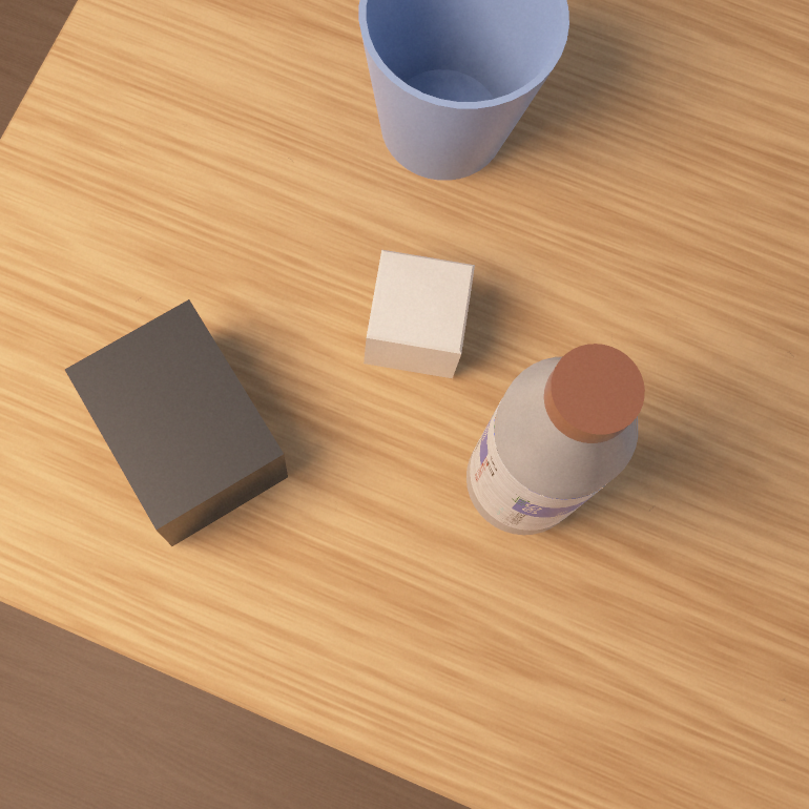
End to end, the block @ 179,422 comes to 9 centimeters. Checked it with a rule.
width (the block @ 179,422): 6 centimeters
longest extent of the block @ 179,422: 9 centimeters
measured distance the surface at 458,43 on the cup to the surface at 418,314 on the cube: 15 centimeters
